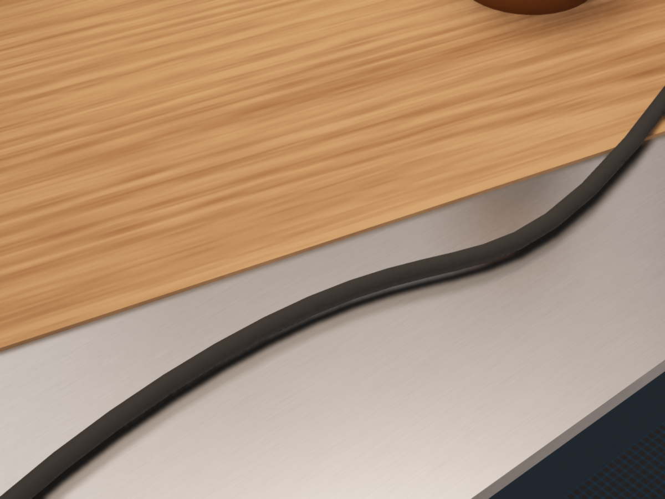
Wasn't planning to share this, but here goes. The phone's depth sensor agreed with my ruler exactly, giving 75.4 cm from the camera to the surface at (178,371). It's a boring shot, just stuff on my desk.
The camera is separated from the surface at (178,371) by 75.4 cm.
